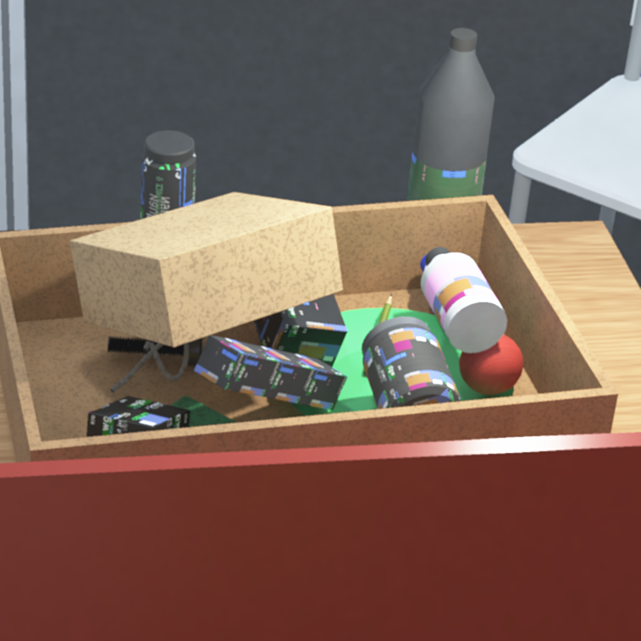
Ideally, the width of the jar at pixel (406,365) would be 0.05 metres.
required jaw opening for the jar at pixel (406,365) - 0.08 metres.
